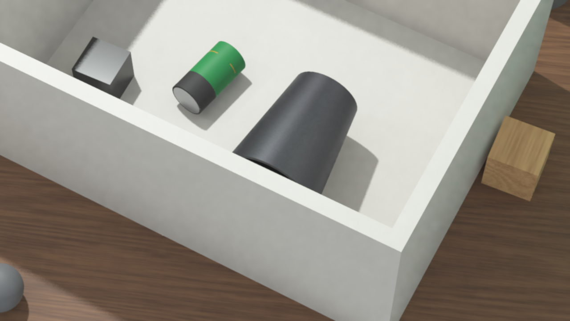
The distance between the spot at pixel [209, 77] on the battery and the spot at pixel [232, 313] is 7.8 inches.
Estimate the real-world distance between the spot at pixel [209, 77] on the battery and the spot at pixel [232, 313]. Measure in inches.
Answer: 7.8 inches
